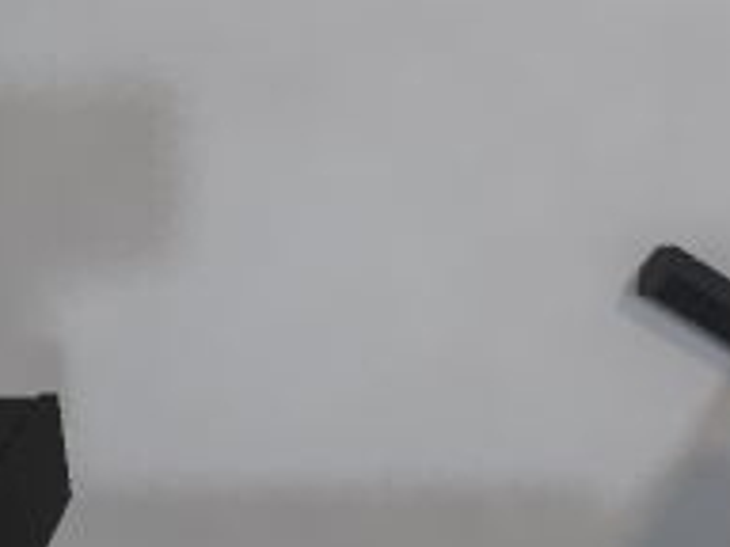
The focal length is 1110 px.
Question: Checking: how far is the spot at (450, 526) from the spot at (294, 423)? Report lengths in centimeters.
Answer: 3.2 cm

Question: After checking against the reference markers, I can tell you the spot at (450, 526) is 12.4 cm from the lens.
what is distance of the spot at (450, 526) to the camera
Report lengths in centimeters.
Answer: 12.4 cm

